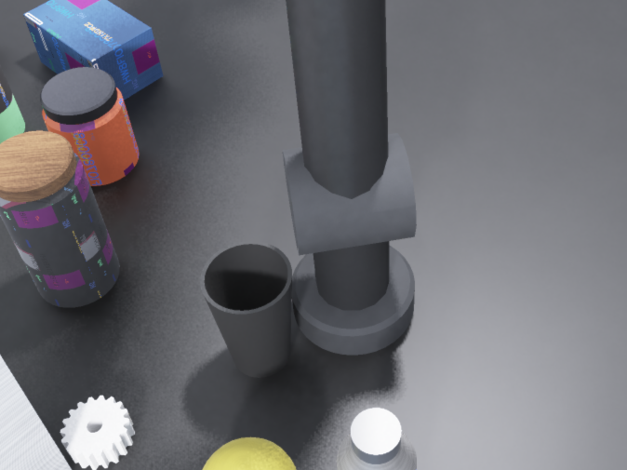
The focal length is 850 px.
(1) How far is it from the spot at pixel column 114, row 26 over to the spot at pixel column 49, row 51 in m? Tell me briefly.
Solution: Estimated: 0.09 m.
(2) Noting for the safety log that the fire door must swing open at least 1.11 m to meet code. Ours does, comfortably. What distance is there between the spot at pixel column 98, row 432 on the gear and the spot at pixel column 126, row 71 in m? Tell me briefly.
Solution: Estimated: 0.41 m.
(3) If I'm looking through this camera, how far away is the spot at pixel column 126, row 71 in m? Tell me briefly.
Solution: The spot at pixel column 126, row 71 sits about 0.89 m away.
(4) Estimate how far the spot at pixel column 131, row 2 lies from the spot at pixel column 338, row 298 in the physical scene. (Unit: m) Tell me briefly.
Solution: It comes to 0.55 m.
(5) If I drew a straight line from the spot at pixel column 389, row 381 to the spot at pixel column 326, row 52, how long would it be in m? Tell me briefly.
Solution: About 0.29 m, straight-line.
